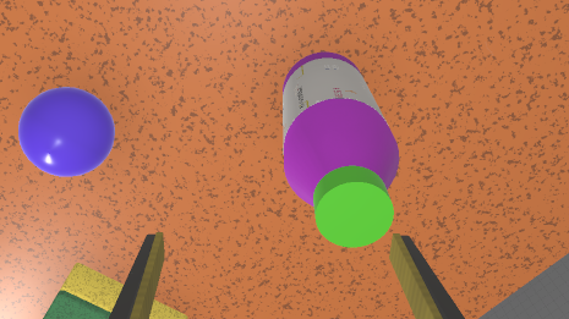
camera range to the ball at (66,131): 273 mm
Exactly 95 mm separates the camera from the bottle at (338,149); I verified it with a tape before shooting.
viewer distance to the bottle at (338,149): 95 mm
